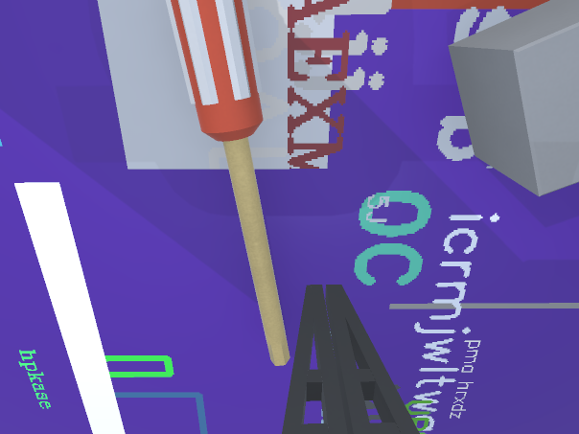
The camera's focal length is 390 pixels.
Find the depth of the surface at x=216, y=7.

8.2 centimeters

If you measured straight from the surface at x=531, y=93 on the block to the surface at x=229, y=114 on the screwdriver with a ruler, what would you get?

6.3 centimeters

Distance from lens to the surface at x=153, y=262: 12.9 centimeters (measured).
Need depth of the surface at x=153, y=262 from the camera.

12.9 centimeters

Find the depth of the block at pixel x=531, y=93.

7.6 centimeters

